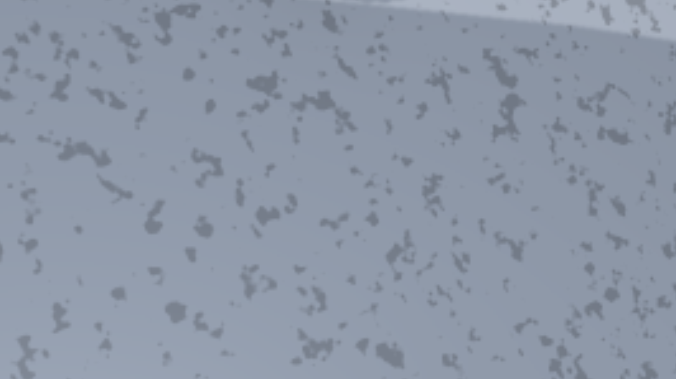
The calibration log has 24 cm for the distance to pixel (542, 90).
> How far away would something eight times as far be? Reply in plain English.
It works out to 192 cm.
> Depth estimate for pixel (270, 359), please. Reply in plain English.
The distance from the camera to pixel (270, 359) is 19.9 cm.
